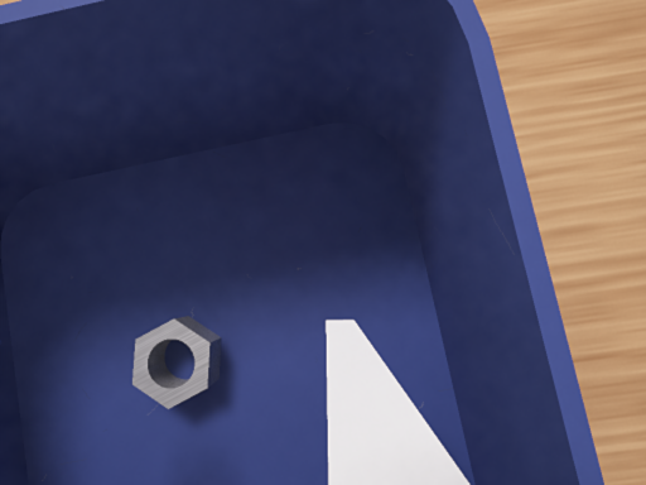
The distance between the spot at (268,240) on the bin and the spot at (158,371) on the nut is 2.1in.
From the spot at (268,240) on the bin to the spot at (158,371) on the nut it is 2.1in.
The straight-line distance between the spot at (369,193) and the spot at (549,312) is 3.3in.
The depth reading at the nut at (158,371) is 5.2in.
